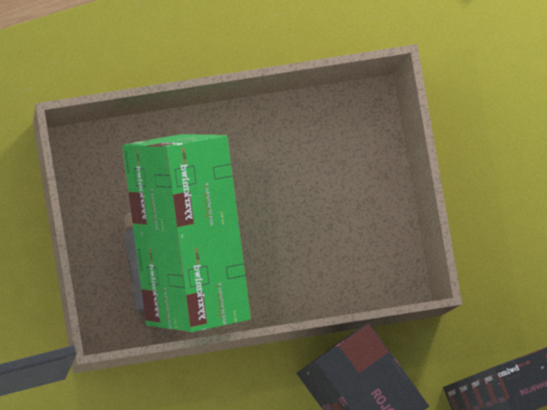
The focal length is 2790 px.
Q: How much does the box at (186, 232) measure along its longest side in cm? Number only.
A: 19
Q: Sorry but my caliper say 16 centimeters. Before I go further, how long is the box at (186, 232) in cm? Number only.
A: 16
